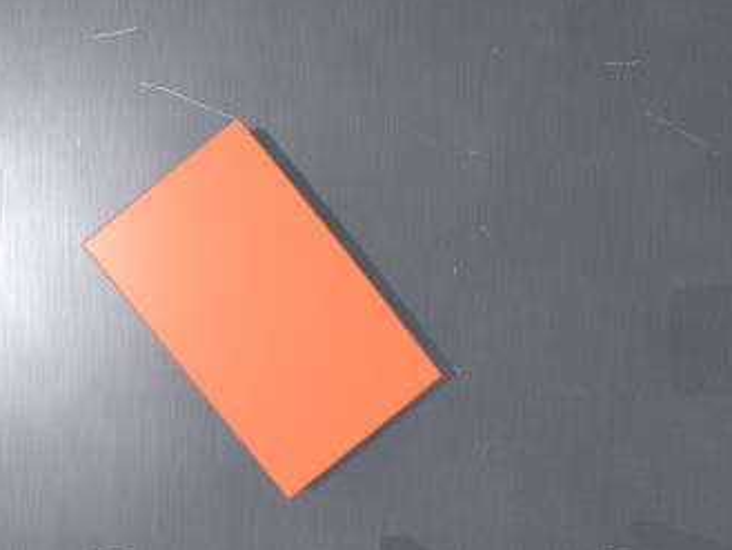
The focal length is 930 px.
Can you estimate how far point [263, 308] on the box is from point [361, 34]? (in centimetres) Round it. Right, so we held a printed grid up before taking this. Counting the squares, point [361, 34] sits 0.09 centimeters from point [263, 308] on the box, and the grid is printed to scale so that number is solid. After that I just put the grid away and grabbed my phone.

It looks closer to 12 centimeters, so I'd double-check that 0.09 centimeters.

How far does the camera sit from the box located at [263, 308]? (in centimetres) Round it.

32 centimeters

